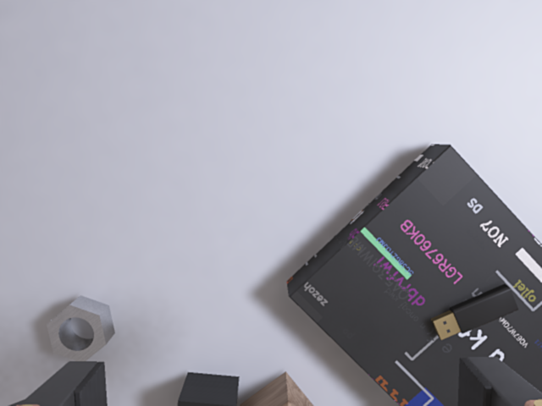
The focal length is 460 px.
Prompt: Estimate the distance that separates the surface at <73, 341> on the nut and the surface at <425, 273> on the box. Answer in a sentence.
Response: In the real scene, the surface at <73, 341> on the nut and the surface at <425, 273> on the box are separated by 21 centimetres, point to point.

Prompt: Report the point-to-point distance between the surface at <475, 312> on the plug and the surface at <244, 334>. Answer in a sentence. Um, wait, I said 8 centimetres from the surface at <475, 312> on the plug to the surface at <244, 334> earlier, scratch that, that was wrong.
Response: Measured in 3D, the distance from the surface at <475, 312> on the plug to the surface at <244, 334> is 14 centimetres.

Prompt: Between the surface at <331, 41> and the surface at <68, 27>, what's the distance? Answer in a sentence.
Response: Between the surface at <331, 41> and the surface at <68, 27>, the distance is 15 centimetres.

